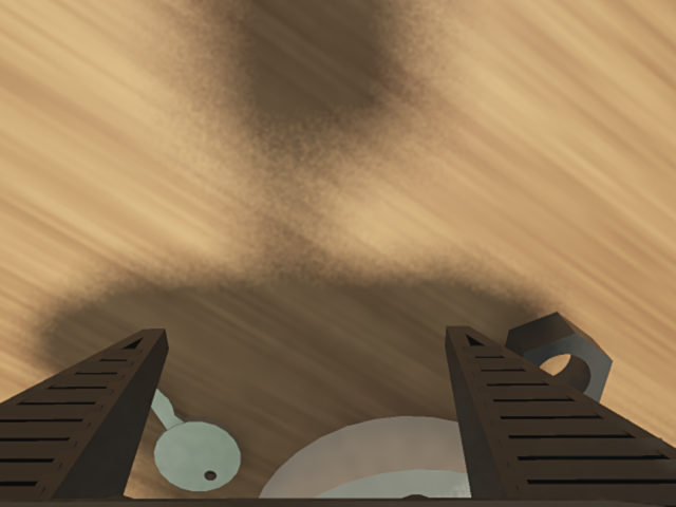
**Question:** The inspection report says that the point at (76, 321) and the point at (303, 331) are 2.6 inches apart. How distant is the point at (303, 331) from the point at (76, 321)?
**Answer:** 2.6 inches

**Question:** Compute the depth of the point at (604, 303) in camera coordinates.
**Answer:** 6.9 inches

